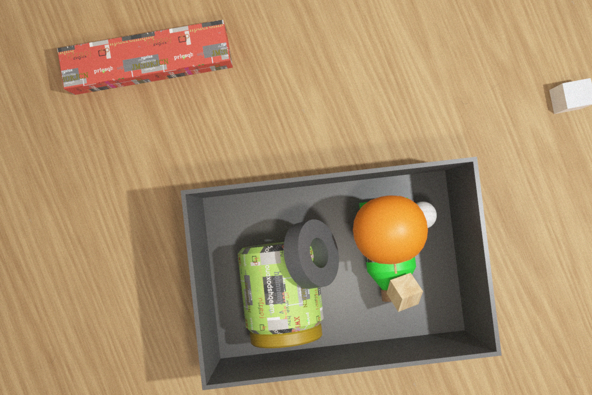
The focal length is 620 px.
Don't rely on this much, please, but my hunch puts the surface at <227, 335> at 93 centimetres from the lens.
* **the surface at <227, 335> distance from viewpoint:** 74 centimetres
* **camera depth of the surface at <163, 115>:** 75 centimetres
